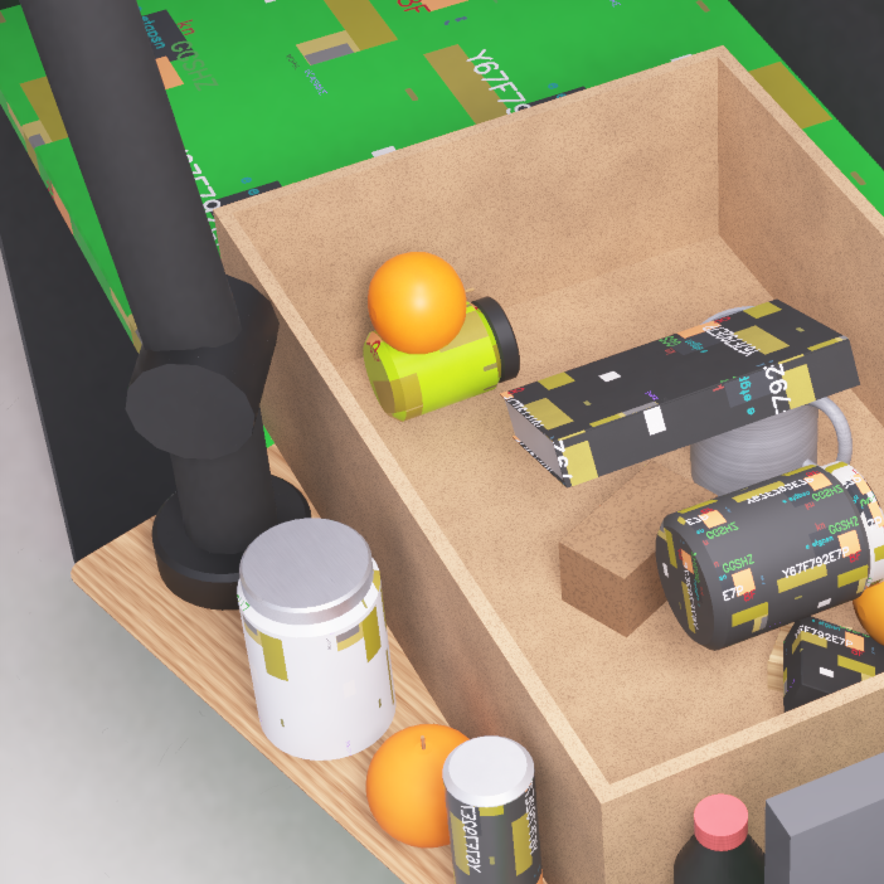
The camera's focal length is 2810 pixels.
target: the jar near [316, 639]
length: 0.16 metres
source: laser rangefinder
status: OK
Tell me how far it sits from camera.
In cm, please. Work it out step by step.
Physical size = 16.0 cm (from the question)
Edges: (299, 519), (333, 758)
Size in pixels = sqrt((333 - 299)**2 + (758 - 519)**2) = 241 px
Distance = focal length * physical size / size in pixels = 2810 * 16.0 / 241 = 186.6 cm
